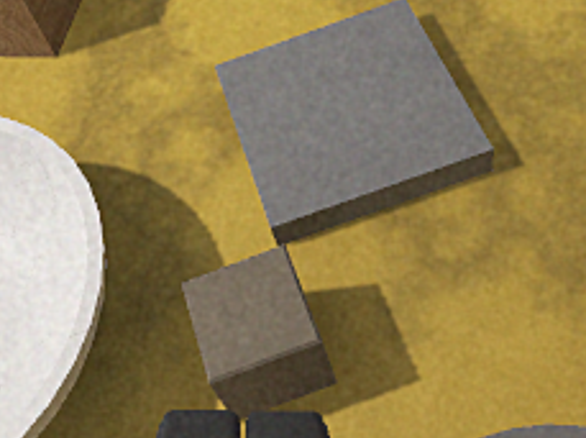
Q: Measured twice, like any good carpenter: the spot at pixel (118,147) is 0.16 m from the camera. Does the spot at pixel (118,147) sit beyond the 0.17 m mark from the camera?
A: nope
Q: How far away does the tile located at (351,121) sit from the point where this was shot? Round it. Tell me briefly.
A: 0.15 m.
